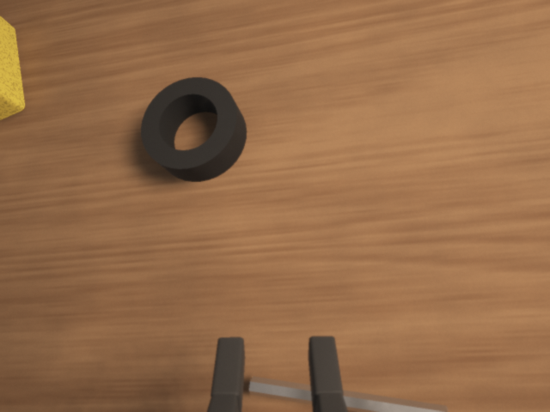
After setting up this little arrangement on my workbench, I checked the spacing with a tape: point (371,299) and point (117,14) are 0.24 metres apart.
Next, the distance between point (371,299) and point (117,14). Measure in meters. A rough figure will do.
0.24
